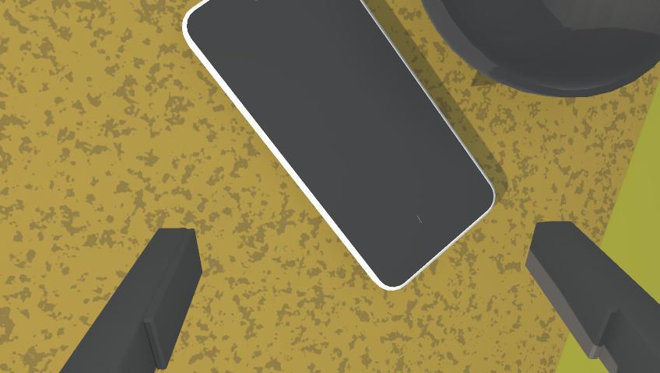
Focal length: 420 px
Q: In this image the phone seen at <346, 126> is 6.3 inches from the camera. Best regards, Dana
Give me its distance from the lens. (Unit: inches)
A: Along the camera's viewing axis, the phone seen at <346, 126> is 6.3 inches out.
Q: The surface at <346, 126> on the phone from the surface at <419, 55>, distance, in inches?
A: As the crow flies, the surface at <346, 126> on the phone to the surface at <419, 55> is 1.8 inches.
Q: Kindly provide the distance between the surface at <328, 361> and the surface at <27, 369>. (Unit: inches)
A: A straight line from the surface at <328, 361> to the surface at <27, 369> would be 4.2 inches long.
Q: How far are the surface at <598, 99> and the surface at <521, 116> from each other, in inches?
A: Taking depth into account, the surface at <598, 99> and the surface at <521, 116> are 1.6 inches apart.
